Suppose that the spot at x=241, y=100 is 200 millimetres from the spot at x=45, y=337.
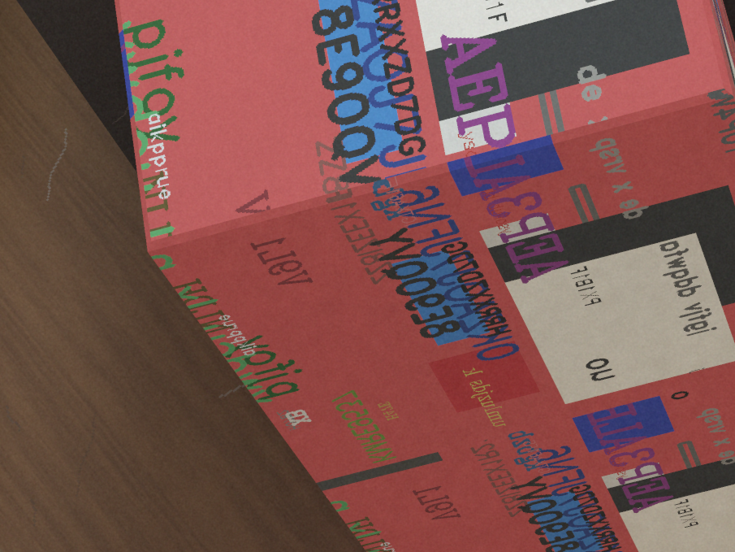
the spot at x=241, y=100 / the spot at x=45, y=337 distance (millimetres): 200
